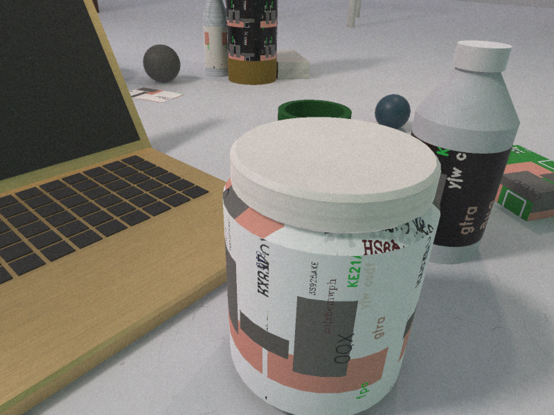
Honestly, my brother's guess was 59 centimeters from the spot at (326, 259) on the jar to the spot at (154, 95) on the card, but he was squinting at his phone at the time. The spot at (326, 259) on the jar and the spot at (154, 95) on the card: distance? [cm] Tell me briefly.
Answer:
Straight line: 58.1 centimeters.
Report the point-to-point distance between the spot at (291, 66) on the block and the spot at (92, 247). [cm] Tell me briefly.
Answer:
Around 57.3 centimeters, point to point.
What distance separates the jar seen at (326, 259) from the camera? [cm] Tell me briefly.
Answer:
Approximately 13.5 centimeters.
